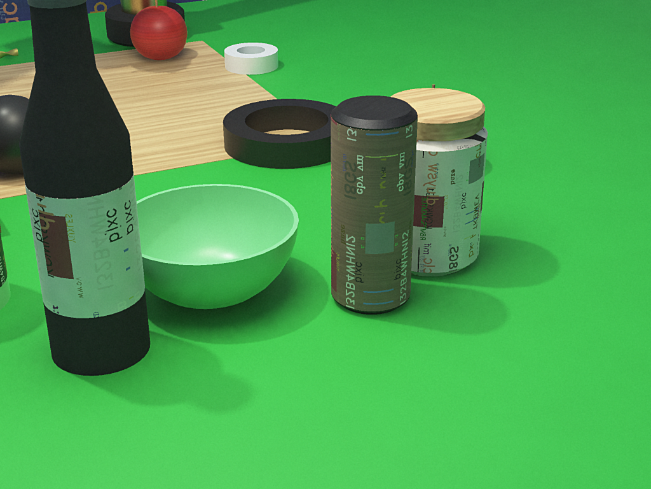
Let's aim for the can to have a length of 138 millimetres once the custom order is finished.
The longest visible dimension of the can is 139 millimetres.
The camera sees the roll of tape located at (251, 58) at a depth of 1094 millimetres.
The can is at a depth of 609 millimetres.
